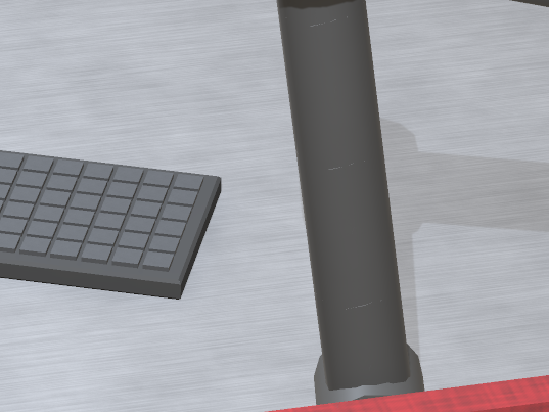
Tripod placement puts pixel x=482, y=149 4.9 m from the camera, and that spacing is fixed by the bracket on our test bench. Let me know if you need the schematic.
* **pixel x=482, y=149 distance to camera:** 4.9 m
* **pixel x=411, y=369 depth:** 4.2 m
